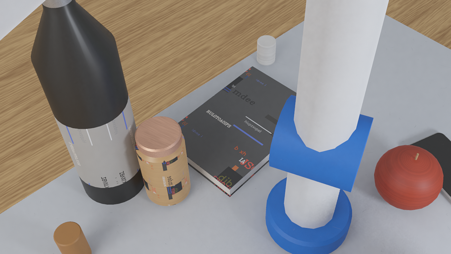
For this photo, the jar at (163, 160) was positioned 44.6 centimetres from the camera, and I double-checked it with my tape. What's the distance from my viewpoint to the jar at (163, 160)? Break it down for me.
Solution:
Distance from the camera = 44.6 cm (from the question)
There's nothing to calculate: the depth is 44.6 cm.
